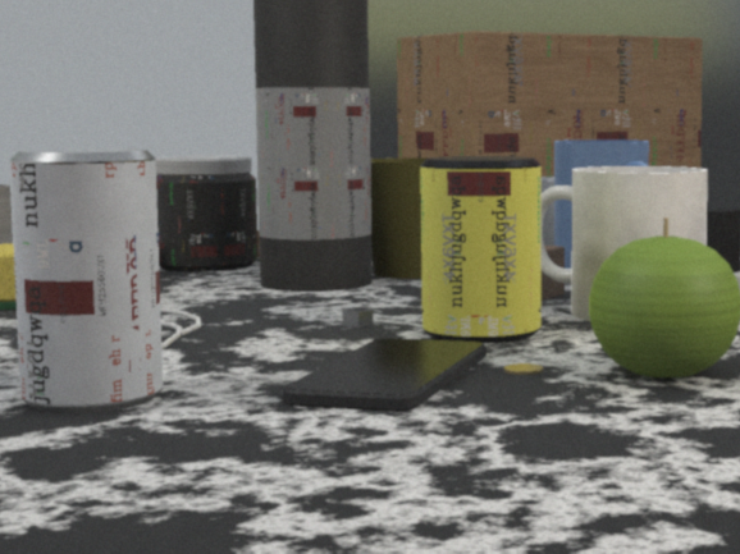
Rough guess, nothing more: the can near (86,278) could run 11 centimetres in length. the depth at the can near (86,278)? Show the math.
Physical size ≈ 12.3 cm
Opposite edges: (82, 149), (91, 412)
Apparent size = √((91 − 82)² + (412 − 149)²) = 263 px
Focal length ≈ 1310 px
Distance = focal length × physical size ÷ apparent size = 1310 × 12.3 ÷ 263 = 61.3 cm
